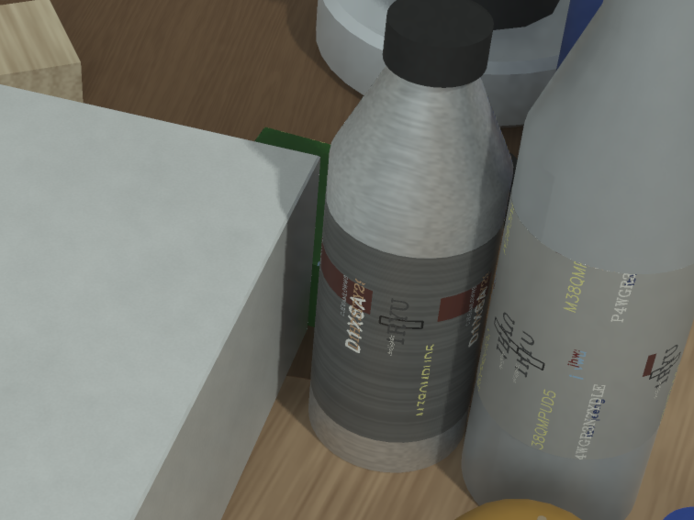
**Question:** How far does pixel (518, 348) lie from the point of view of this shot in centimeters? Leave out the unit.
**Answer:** 42.3

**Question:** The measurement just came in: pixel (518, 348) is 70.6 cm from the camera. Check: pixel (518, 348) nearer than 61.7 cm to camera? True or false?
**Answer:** False

